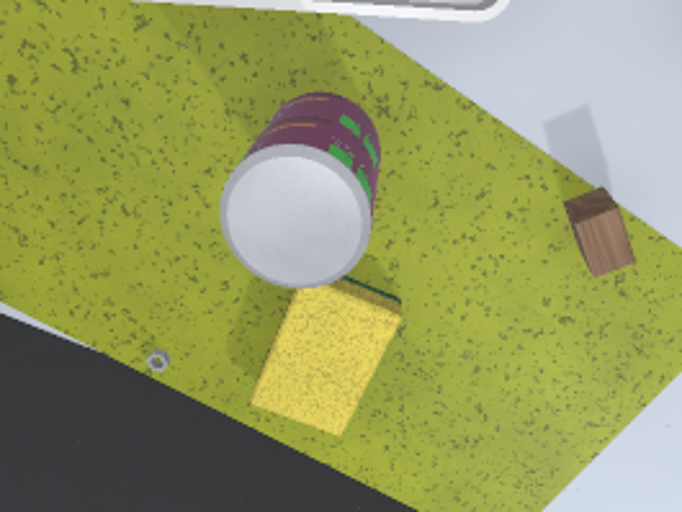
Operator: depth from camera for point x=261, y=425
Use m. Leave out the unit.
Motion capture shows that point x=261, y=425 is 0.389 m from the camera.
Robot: 0.389
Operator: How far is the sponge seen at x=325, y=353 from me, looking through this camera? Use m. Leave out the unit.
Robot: 0.344
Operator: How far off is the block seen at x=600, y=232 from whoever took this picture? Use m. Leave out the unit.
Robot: 0.3
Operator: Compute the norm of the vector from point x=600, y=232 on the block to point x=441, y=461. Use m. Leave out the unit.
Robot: 0.163
